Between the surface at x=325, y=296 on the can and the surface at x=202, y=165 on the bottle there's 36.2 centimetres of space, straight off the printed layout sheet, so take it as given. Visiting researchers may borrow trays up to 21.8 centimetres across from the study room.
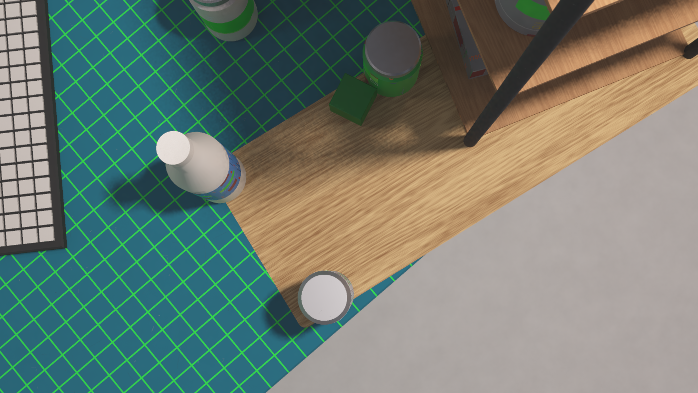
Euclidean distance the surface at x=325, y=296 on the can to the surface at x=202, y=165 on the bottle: 36.2 centimetres
